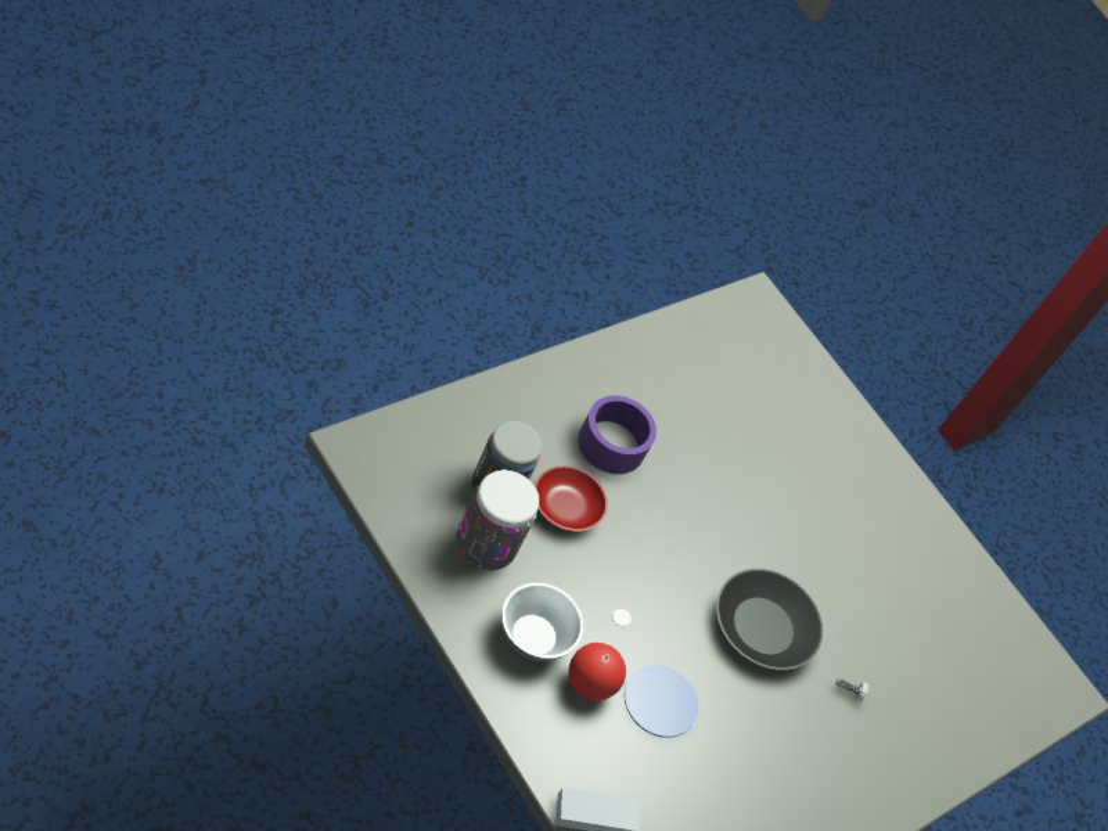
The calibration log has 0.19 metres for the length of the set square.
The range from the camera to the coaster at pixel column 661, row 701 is 1.95 metres.
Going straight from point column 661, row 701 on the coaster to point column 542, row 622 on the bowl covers 0.17 metres.
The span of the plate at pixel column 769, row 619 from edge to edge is 0.14 metres.
